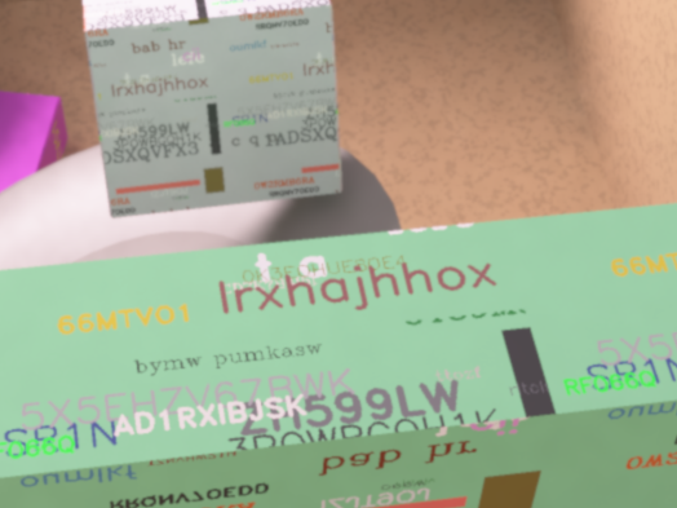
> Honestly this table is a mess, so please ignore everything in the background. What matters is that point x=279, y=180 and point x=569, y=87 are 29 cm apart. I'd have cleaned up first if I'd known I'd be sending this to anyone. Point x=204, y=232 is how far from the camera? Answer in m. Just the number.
0.973
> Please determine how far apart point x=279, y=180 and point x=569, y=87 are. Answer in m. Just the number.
0.29
